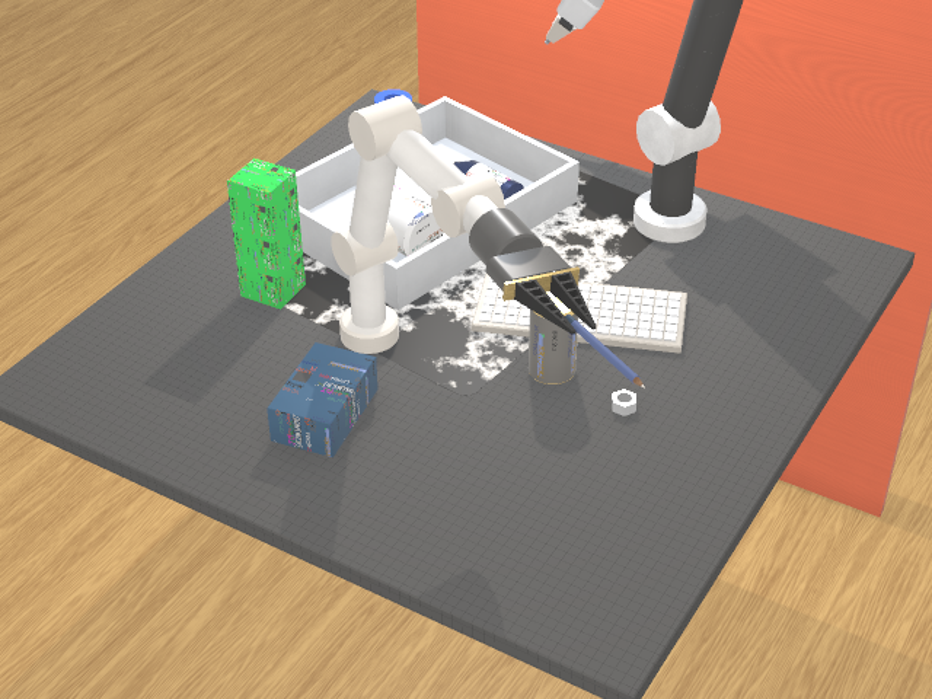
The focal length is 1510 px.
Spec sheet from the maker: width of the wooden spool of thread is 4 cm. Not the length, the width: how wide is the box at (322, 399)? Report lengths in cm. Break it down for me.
Depth ≈ 200.8 cm
Endpoints: (290, 377), (356, 420)
Span in the image = sqrt((356 - 290)^2 + (420 - 377)^2) = 79 px
Physical span = depth * span in the image / focal length = 200.8 * 79 / 1510 = 10.5 cm
